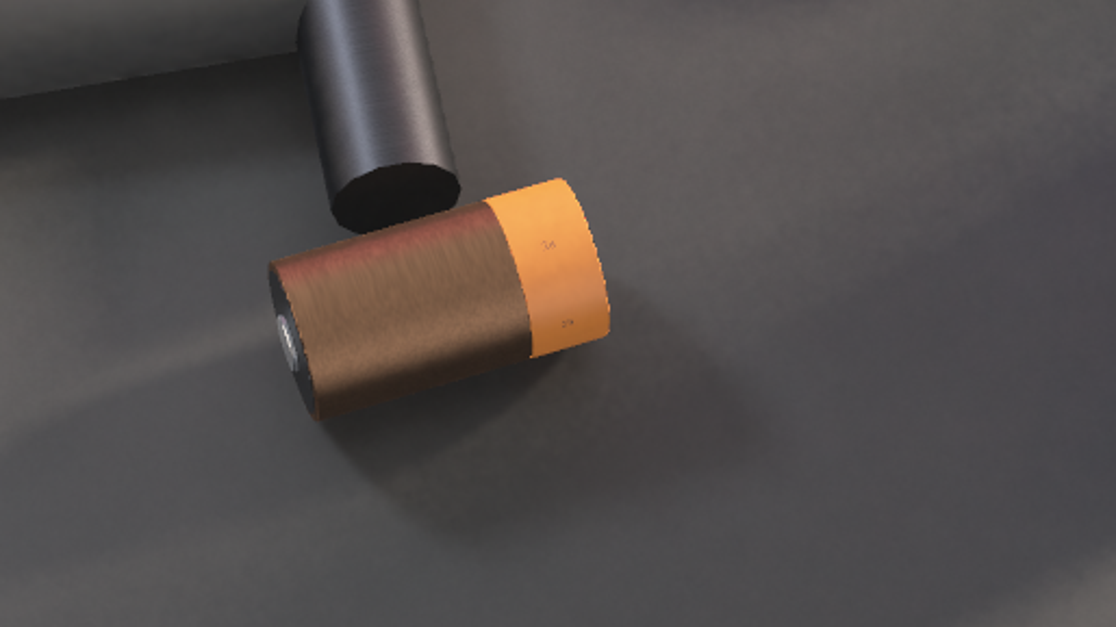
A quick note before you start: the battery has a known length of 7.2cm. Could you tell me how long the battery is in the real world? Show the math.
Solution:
Actual span ~ 7.2 cm (given)
No estimate is needed, so the answer is 7.2 cm.
